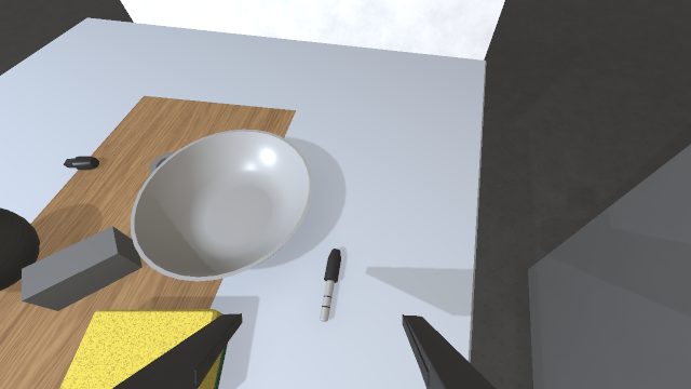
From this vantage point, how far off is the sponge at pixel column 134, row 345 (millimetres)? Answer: 190 mm
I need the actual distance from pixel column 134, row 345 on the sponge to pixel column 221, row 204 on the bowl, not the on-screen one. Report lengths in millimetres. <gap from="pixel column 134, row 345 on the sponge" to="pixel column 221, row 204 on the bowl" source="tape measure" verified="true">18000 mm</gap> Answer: About 127 mm, going by the photo. Is 18000 mm a typo?
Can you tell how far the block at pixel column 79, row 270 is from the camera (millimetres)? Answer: 222 mm
